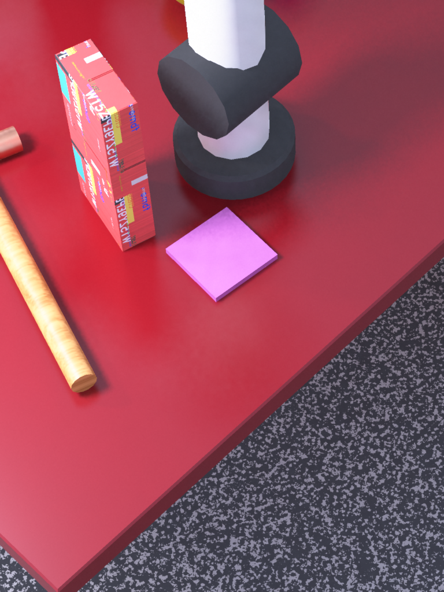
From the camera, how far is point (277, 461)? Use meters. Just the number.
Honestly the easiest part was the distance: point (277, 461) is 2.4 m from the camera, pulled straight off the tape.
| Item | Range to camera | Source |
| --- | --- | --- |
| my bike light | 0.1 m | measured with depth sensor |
2.4
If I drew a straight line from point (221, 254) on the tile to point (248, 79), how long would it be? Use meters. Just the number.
0.2
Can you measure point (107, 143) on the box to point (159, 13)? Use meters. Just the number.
0.4
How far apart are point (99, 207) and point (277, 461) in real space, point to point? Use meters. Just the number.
0.8
